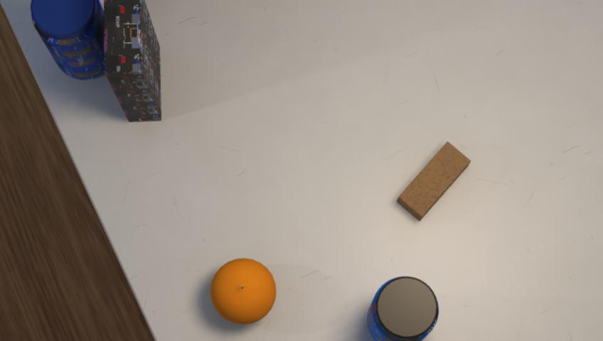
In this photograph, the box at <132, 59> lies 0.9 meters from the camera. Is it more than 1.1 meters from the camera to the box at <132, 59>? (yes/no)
no
